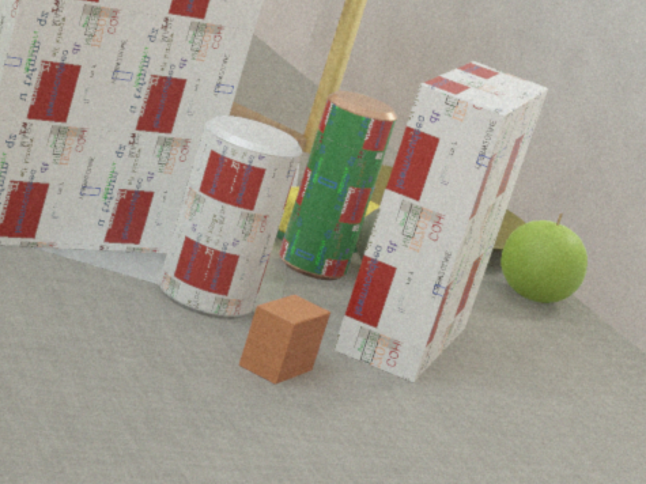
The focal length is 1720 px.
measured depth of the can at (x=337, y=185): 124.7 cm.
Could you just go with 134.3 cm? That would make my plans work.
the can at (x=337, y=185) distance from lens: 124.7 cm.
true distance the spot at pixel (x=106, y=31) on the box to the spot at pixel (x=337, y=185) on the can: 22 cm.
